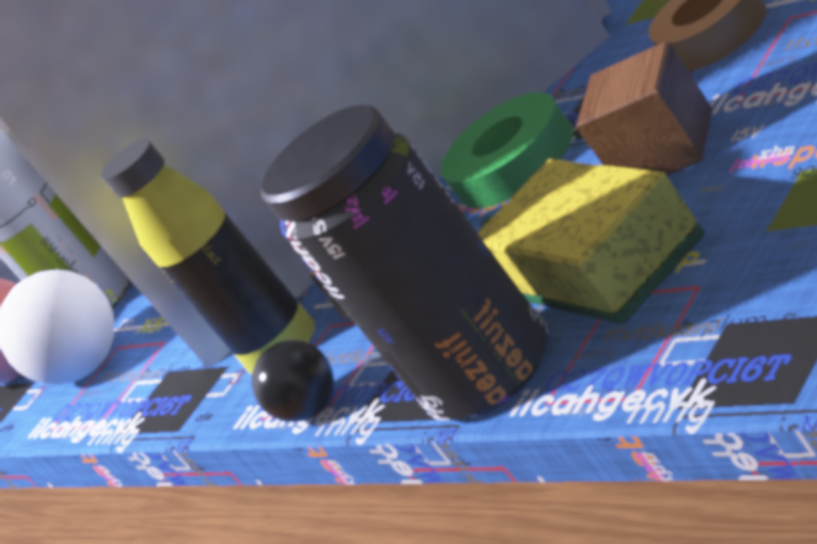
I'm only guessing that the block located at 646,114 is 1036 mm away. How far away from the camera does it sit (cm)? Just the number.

90.1

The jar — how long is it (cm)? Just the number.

14.5

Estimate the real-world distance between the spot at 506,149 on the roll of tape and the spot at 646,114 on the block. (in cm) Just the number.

11.9

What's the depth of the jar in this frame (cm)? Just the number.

80.6

